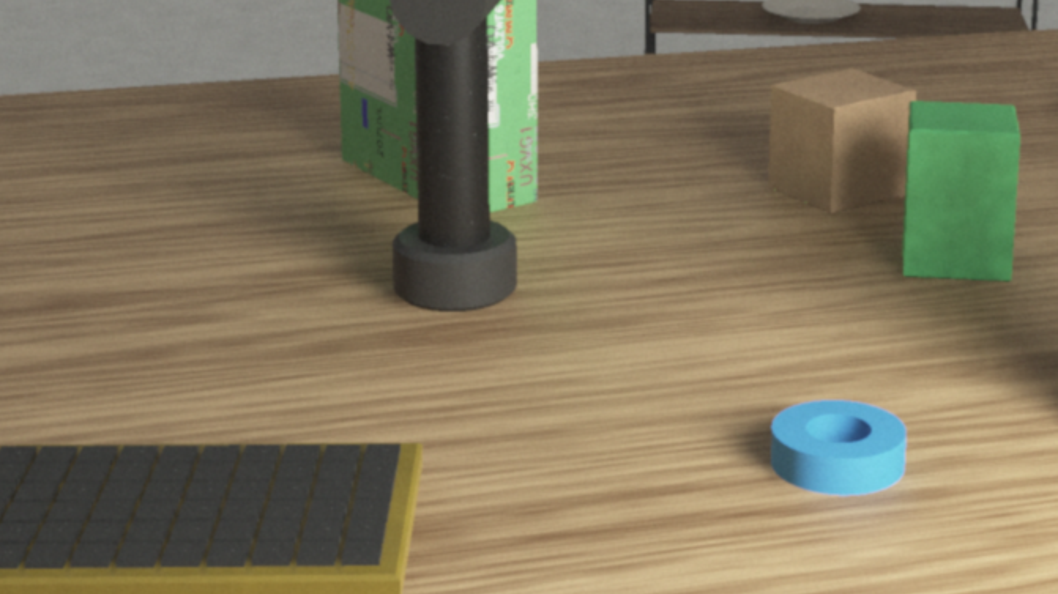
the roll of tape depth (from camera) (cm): 102
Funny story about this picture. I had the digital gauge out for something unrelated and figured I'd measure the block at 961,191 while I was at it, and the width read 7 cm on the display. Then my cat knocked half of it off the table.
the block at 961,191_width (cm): 7
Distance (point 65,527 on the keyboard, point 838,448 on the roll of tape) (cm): 38
